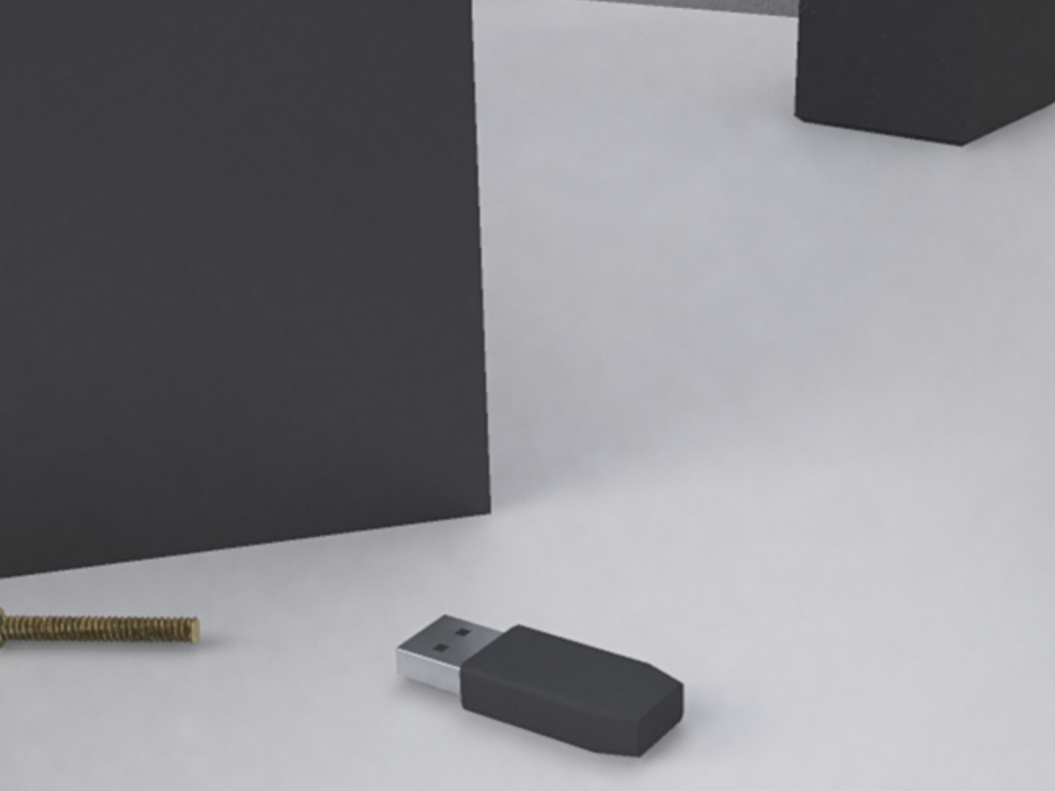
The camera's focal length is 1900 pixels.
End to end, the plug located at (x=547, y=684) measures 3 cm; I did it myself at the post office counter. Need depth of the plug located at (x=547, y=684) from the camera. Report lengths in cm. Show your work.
Real size = 3.0 cm (as stated)
Edge pixels: (405, 643), (675, 724)
Size in pixels = √((675 - 405)² + (724 - 643)²) = 282 px
Distance = focal length · real size / size in pixels = 1900 · 3.0 / 282 = 20.2 cm
